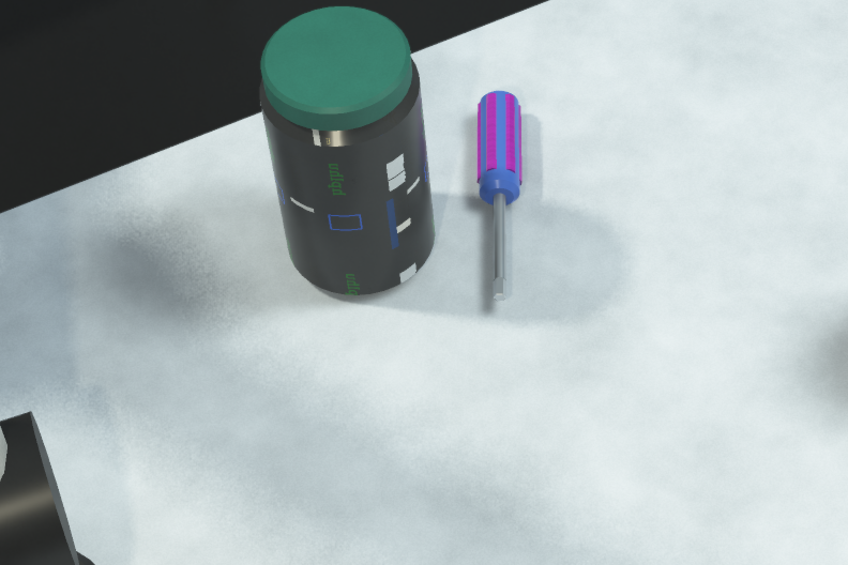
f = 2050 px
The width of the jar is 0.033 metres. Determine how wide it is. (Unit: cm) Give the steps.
True size ≈ 3.3 cm, as given
No estimate is needed, so the answer is 3.3 cm.
